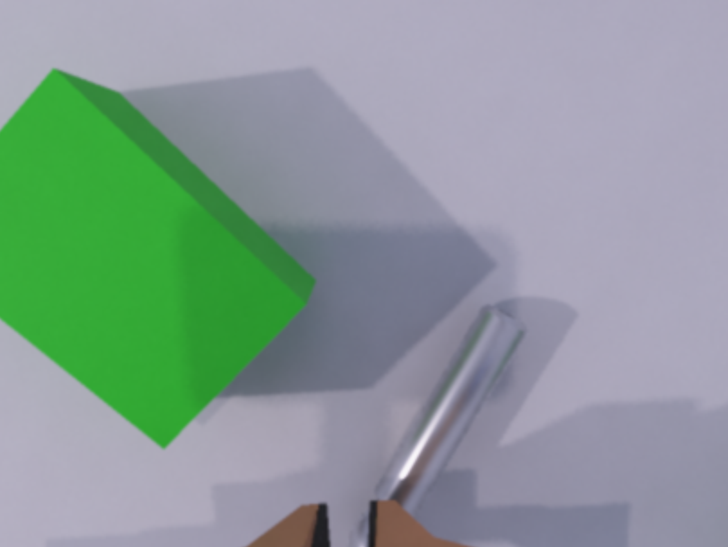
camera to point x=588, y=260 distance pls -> 13.7cm.
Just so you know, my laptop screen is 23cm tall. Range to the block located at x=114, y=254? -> 10.9cm.
